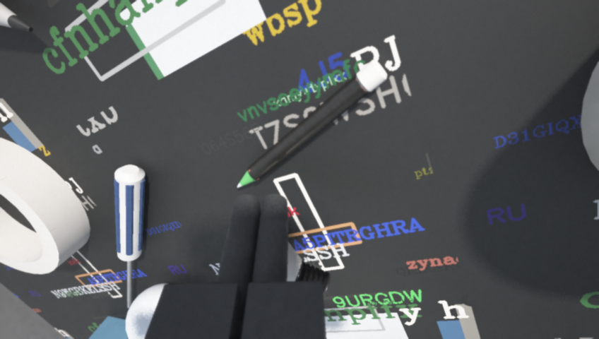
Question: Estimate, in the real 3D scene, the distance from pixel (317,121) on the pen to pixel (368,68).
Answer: Approximately 1.1 in

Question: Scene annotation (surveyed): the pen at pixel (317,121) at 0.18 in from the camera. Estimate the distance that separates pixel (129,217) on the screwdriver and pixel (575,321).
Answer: Approximately 9.6 in

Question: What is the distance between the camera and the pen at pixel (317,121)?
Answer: 0.18 in can't be right. It looks like about 4.5 in.

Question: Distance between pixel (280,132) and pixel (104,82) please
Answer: Approximately 3.6 in

